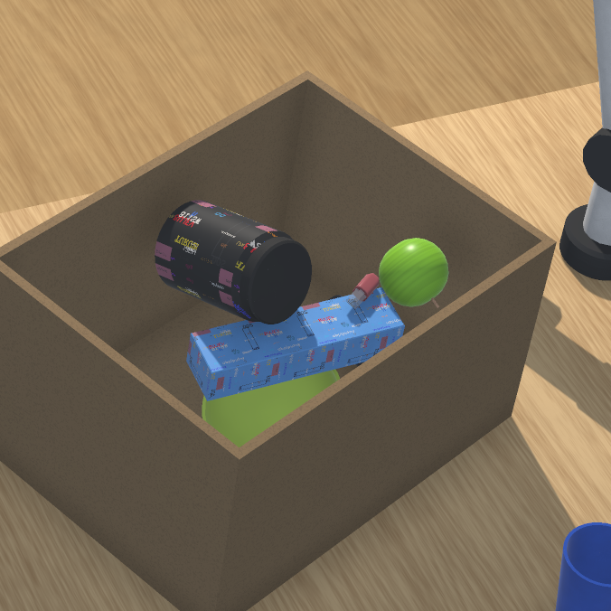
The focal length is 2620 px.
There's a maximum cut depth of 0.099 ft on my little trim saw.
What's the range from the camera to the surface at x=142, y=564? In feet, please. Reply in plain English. The distance between the lens and the surface at x=142, y=564 is 7.3 ft.
